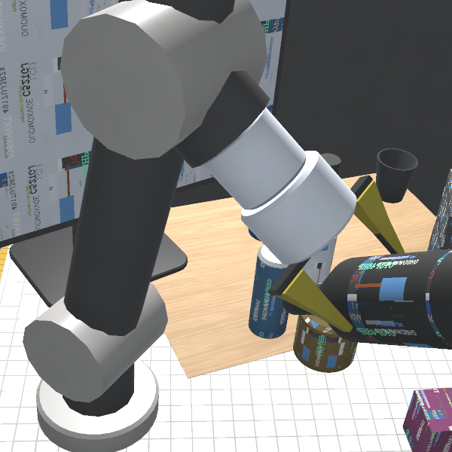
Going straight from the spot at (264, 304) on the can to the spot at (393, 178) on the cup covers 42.3 cm.
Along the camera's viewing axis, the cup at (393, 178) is 139 cm out.
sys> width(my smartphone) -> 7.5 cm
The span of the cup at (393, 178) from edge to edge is 6.2 cm.
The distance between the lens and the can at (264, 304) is 107.3 cm.
